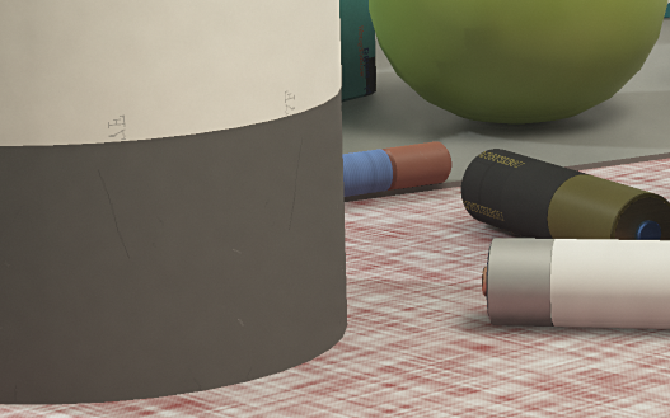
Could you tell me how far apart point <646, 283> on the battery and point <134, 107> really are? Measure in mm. approx 91 millimetres
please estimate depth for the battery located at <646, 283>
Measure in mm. Maybe 471 millimetres.
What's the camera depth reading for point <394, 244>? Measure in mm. I'd estimate 542 millimetres.
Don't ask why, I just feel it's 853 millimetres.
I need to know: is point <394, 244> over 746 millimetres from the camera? No
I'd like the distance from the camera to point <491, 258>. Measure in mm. Maybe 476 millimetres.
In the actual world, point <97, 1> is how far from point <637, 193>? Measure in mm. ~123 millimetres
